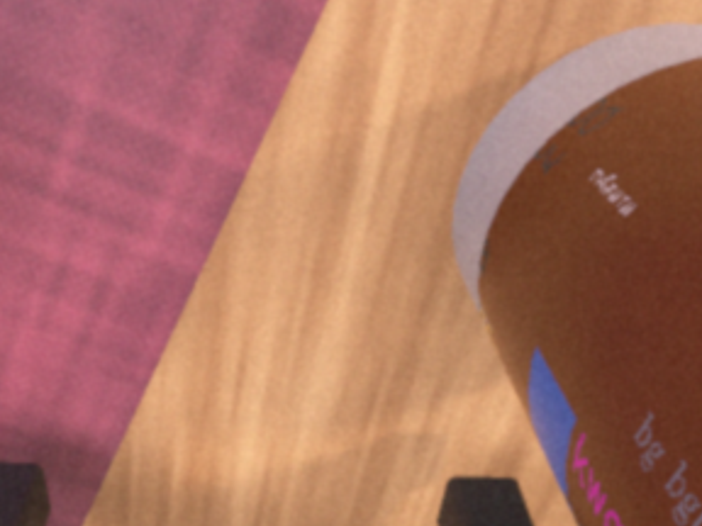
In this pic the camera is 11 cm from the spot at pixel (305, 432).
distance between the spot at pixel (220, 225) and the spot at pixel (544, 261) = 4.1 cm
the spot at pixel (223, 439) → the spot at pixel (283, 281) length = 2.8 cm
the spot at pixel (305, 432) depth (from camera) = 11 cm
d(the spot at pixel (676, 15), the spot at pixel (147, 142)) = 5.8 cm
